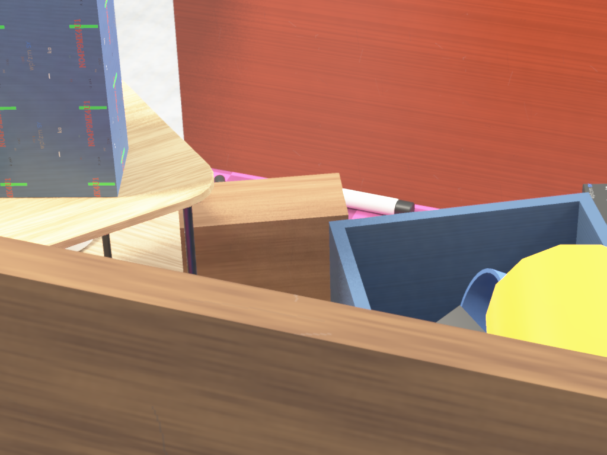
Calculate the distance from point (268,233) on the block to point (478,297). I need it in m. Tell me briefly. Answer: It comes to 0.19 m.
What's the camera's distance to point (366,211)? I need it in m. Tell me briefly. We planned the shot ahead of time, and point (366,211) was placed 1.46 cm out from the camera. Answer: 1.46 cm can't be right. It looks like about 1.46 m.
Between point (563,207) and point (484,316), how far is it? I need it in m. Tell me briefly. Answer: 0.11 m
